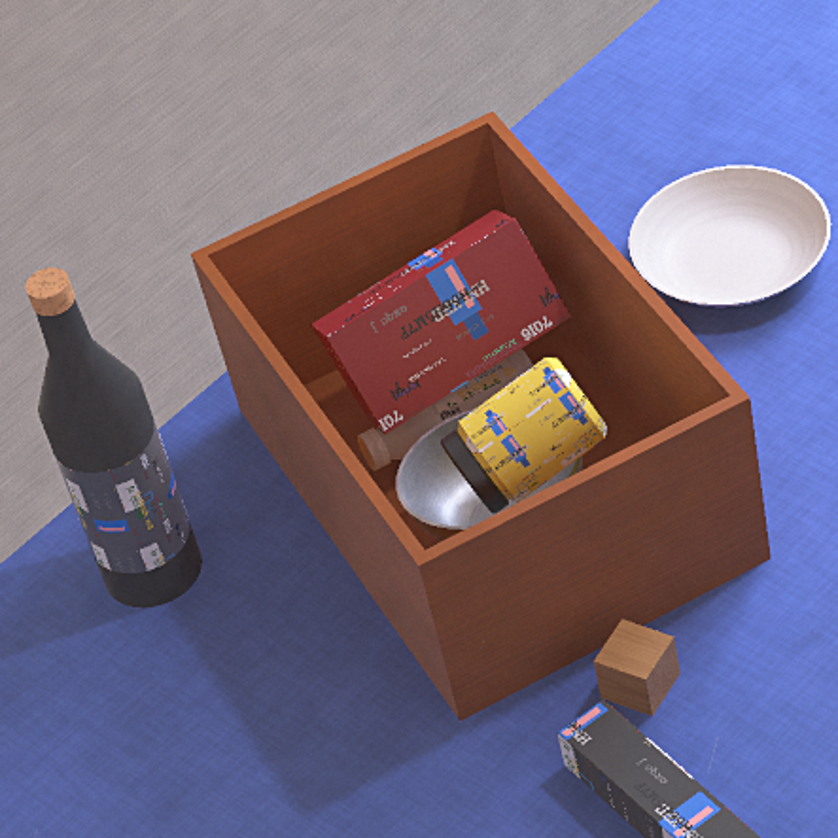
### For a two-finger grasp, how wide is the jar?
Approx. 0.07 m.

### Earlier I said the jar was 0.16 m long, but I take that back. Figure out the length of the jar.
Approx. 0.1 m.

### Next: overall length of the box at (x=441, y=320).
Approx. 0.17 m.

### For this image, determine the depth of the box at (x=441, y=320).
Approx. 2.19 m.

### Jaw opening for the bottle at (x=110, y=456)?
Approx. 0.07 m.

